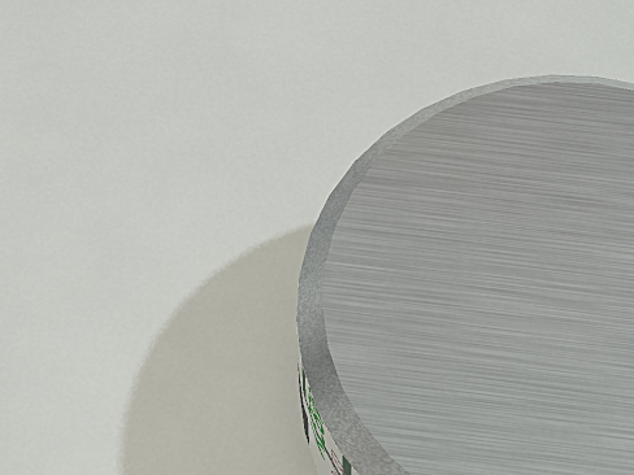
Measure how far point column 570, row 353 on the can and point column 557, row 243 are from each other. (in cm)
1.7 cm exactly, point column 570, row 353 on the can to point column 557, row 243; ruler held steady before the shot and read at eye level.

1.7

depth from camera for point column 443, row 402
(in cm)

27.3

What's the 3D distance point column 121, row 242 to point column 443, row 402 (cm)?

7.2

